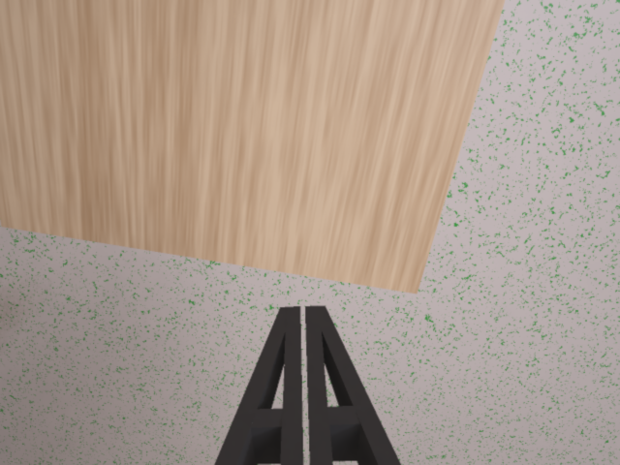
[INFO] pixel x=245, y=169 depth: 0.265 m.
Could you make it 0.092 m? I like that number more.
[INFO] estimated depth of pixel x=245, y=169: 0.265 m.
